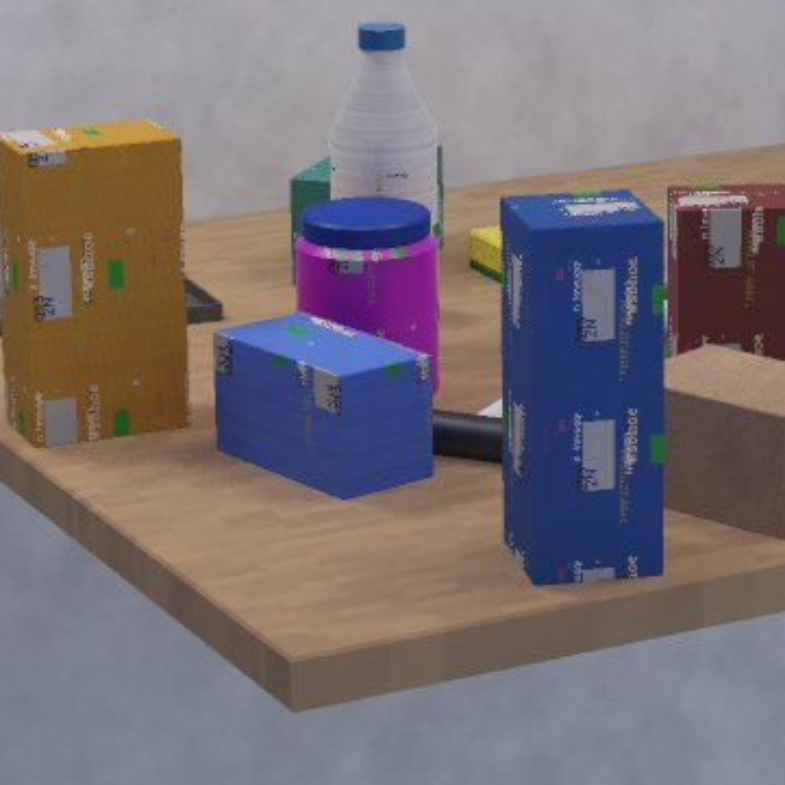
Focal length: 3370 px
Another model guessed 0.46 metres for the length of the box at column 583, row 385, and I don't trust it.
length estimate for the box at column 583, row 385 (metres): 0.21
